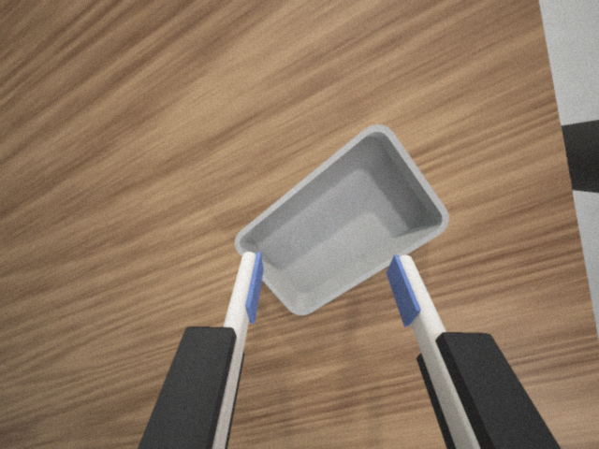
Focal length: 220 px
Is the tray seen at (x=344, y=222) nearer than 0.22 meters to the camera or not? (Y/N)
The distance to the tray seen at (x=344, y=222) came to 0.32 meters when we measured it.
N
